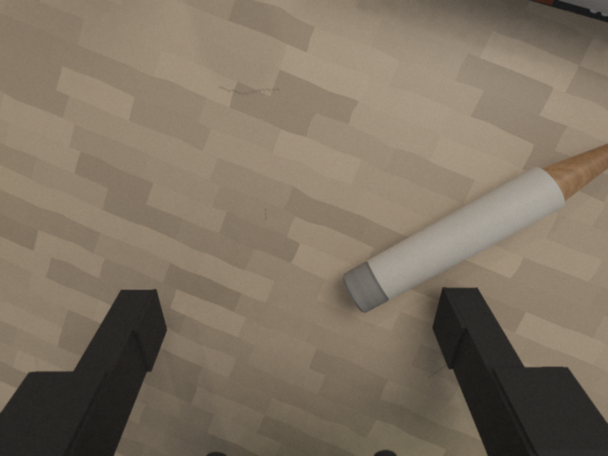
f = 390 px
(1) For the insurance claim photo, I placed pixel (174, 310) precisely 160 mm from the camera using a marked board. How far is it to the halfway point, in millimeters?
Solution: 80 mm
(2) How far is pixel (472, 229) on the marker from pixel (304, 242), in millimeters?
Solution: 60 mm
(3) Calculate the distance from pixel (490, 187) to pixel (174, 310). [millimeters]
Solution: 132 mm
